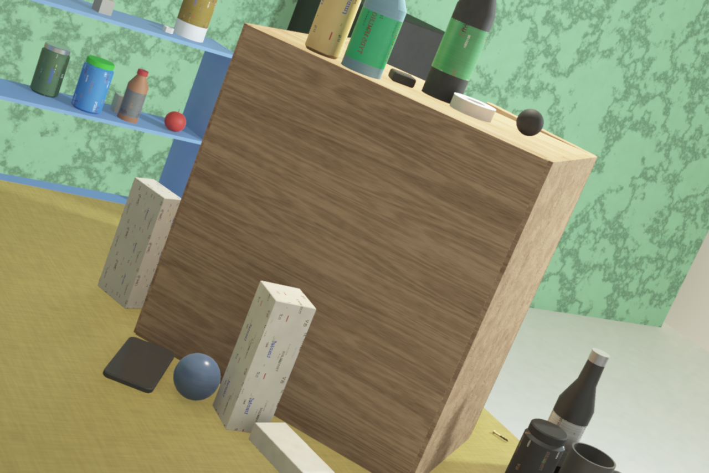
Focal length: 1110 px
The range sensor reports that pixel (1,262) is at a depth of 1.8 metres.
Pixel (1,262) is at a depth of 1.8 metres.
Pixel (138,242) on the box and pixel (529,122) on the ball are 0.7 metres apart.
